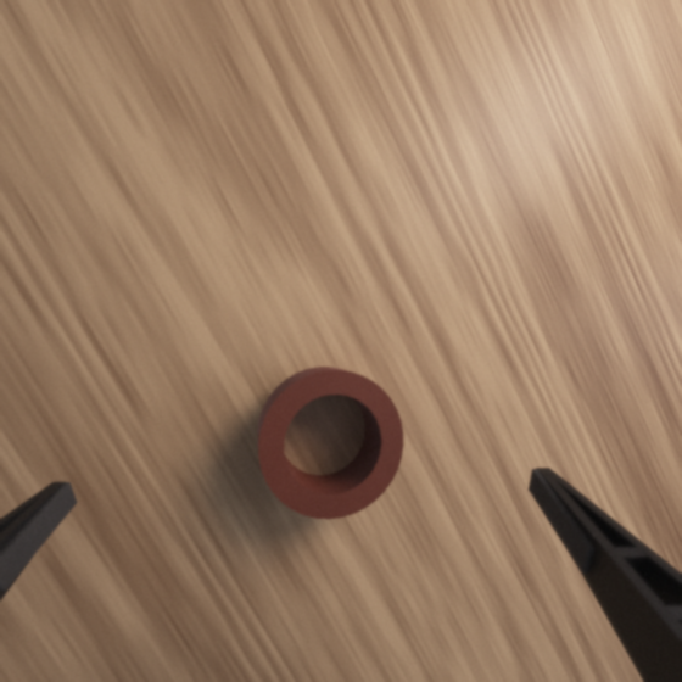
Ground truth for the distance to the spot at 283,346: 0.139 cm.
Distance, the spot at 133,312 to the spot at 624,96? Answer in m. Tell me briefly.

roughly 0.227 metres

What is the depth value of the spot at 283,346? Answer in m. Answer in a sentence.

It looks closer to 0.139 metres, so I'd double-check that 0.139 cm.

